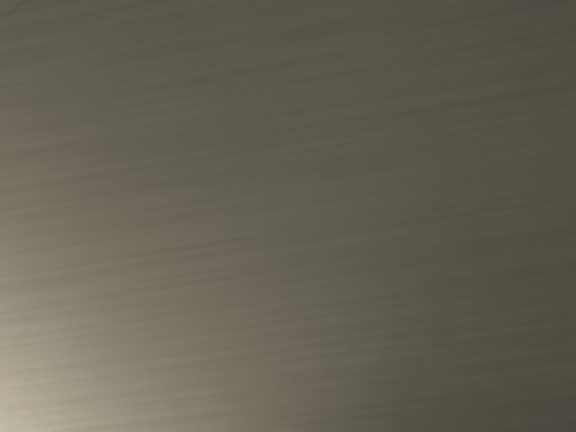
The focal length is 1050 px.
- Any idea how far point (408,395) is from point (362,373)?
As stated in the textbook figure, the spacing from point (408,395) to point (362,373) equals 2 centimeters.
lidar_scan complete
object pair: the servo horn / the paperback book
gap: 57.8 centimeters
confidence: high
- 2 centimeters.
